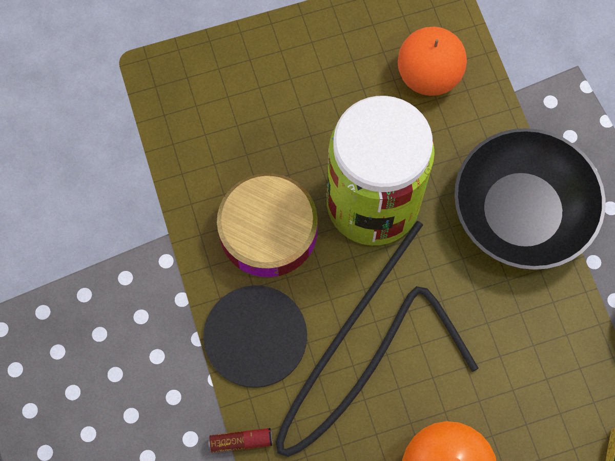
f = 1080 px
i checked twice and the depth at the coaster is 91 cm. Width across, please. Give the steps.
Distance from the camera: about 91.0 cm (given)
Edges: (203, 336), (306, 336)
Size in the image = 306 - 203 = 103 px
True size = distance from the camera * size in the image / focal length = 91.0 * 103 / 1080 = 8.7 cm
